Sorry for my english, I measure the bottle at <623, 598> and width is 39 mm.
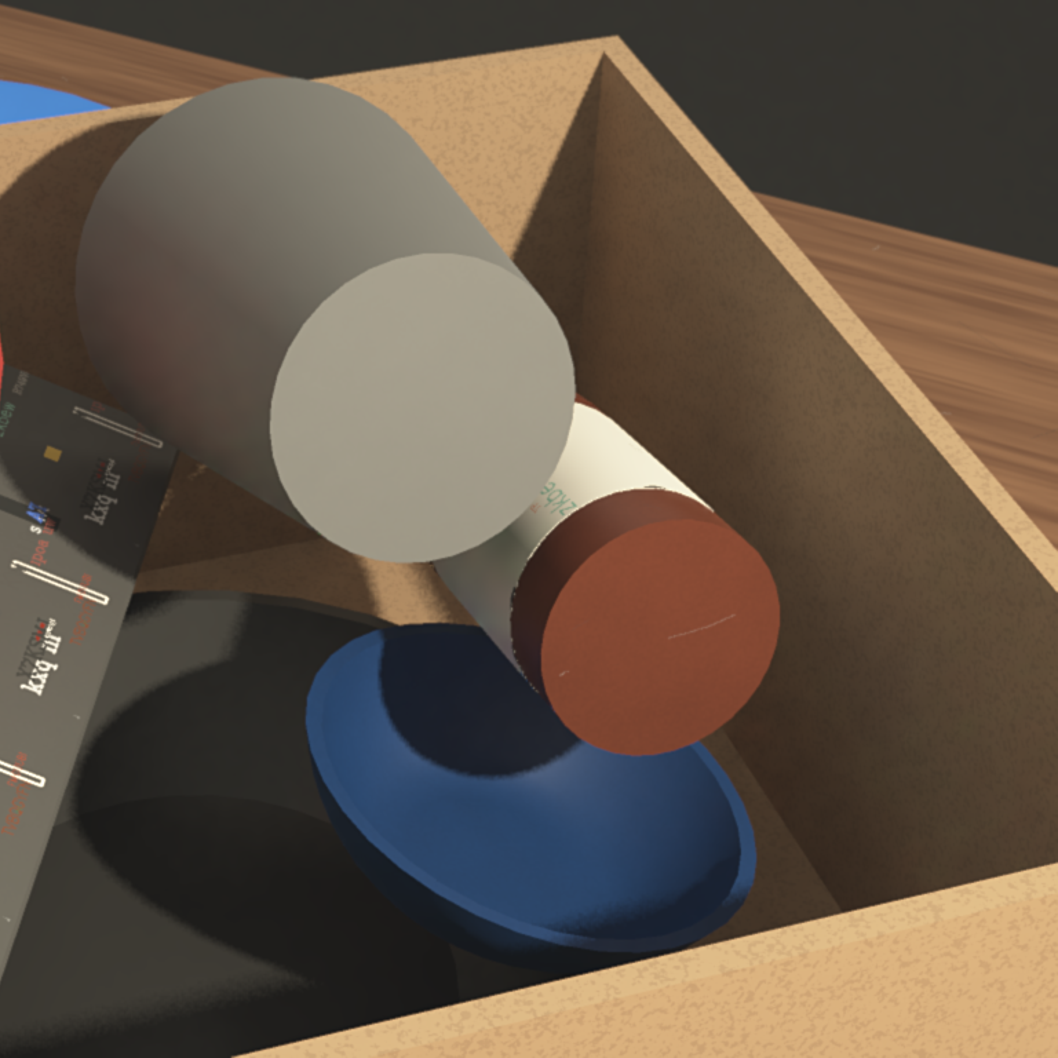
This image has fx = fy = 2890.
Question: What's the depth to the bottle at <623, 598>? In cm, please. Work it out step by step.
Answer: Real size: about 3.9 cm (as stated)
Edge pixels: (522, 513), (739, 707)
Size in pixels = sqrt((739 - 522)^2 + (707 - 513)^2) = 291 px
Depth = focal length * real size / size in pixels = 2890 * 3.9 / 291 = 38.7 cm
